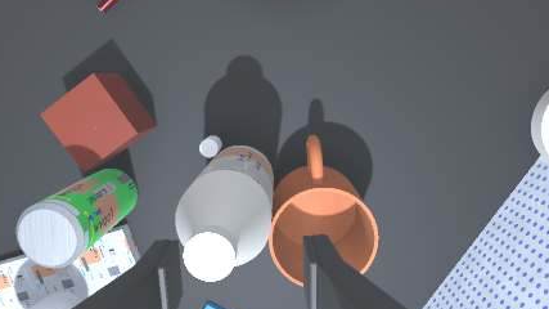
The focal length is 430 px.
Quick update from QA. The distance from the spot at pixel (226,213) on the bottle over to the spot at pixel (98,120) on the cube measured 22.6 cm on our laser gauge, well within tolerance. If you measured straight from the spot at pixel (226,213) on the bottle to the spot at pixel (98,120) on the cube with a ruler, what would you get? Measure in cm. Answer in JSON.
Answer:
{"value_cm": 22.6}
